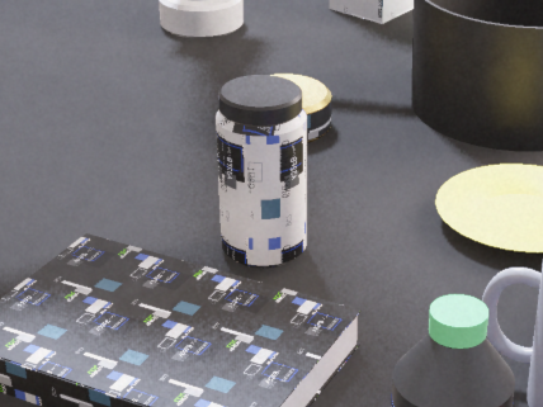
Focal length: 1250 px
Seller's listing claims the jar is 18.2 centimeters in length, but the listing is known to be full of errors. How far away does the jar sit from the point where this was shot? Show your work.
Actual span ≈ 13.9 cm
Opposite edges: (260, 75), (262, 266)
Apparent span = √((262 − 260)² + (266 − 75)²) = 191 px
Depth = focal length × actual span ÷ apparent span = 1250 × 13.9 ÷ 191 = 91.0 cm
